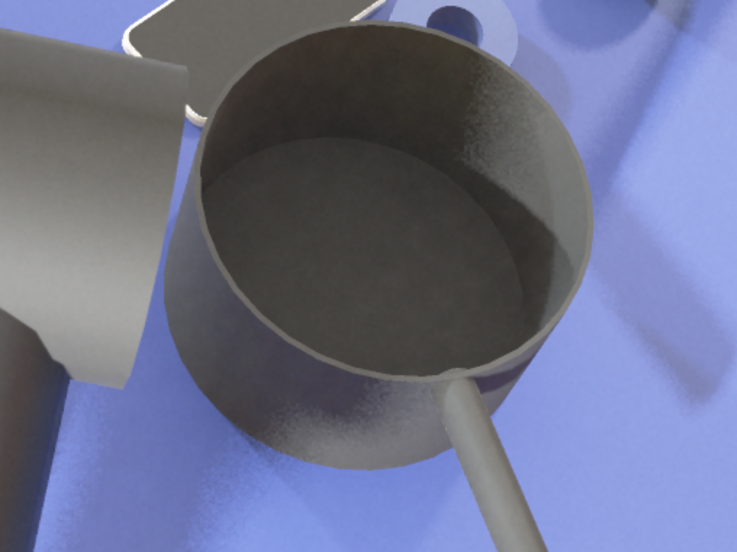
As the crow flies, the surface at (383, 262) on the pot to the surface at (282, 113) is 9 cm.
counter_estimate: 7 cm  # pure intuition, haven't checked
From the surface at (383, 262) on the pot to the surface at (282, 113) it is 9 cm.
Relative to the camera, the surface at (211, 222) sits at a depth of 157 cm.
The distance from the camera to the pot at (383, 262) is 158 cm.
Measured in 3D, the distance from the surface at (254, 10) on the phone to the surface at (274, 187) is 11 cm.
